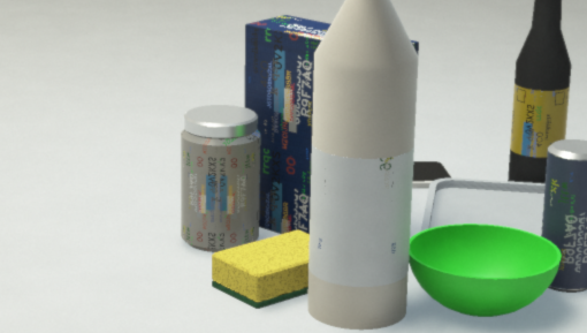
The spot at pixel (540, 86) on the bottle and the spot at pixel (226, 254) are 0.45 meters apart.
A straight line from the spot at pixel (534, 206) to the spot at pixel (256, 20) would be 0.95 meters long.
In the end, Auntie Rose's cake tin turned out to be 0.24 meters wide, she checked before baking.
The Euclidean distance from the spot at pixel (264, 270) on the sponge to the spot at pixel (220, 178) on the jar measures 0.14 meters.
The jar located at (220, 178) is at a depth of 1.47 meters.
